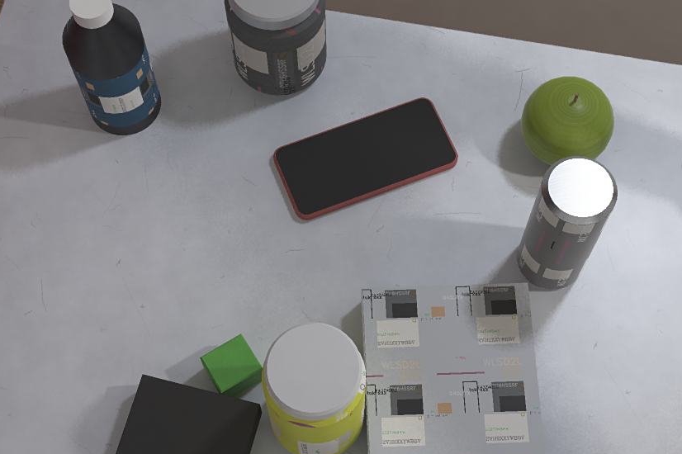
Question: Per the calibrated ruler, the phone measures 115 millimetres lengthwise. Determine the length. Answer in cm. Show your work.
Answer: Physical span ~ 11.5 cm (from the question)
There's nothing to calculate: the length is 11.5 cm.
